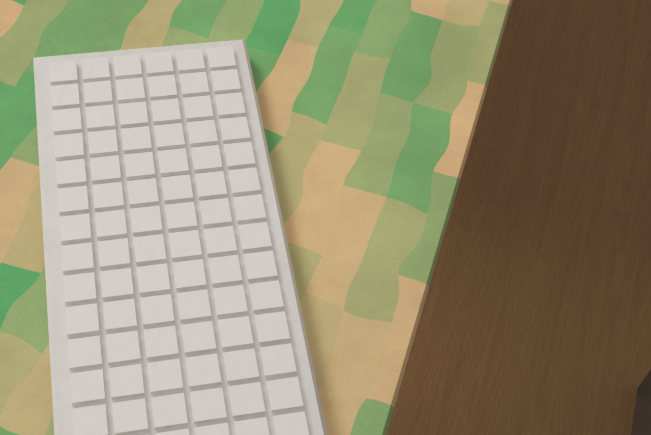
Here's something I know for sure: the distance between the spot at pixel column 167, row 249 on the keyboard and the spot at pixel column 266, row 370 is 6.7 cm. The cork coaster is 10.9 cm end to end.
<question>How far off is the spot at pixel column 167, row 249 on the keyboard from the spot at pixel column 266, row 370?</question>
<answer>Using the given value, 6.7 cm.</answer>
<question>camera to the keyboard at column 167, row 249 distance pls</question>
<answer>42.5 cm from the camera.</answer>
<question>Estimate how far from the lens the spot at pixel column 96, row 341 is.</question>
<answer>It's 39.7 cm away.</answer>
